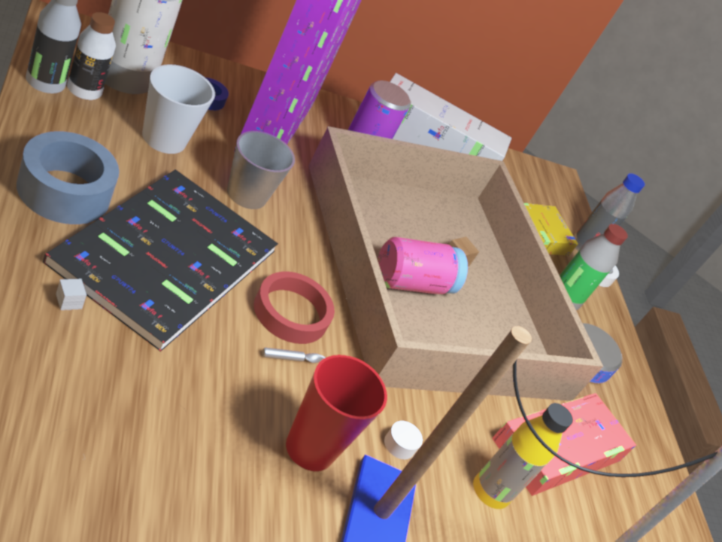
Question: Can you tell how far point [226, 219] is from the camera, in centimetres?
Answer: 124.1

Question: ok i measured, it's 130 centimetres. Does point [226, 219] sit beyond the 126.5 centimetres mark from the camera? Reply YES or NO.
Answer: YES

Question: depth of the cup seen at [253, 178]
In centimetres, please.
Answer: 131.2

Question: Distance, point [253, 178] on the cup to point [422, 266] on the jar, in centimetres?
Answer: 25.7

